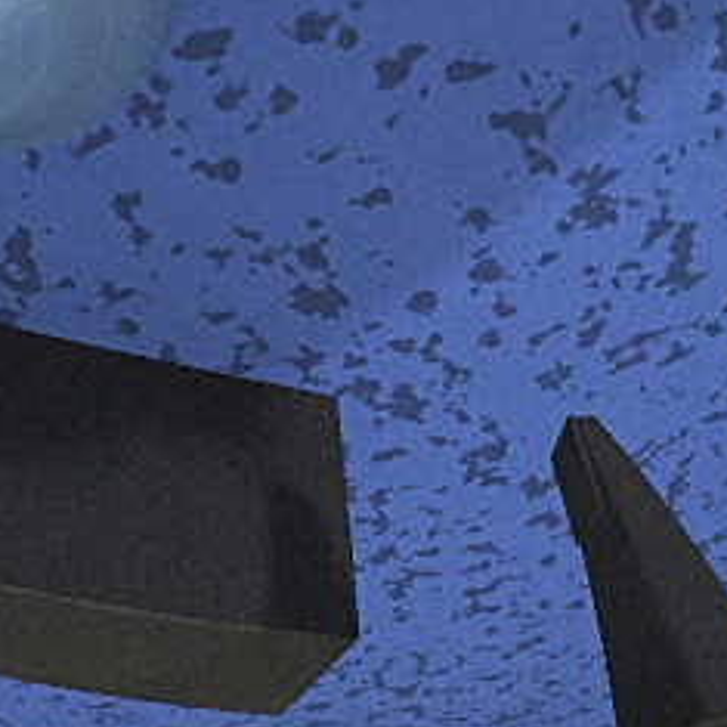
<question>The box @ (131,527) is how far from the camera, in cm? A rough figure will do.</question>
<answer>17 centimetres.</answer>
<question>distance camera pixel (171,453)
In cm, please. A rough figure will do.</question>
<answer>19 centimetres.</answer>
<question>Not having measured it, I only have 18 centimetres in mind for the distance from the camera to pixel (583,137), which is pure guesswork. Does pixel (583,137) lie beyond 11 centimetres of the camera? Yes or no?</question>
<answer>Yes.</answer>
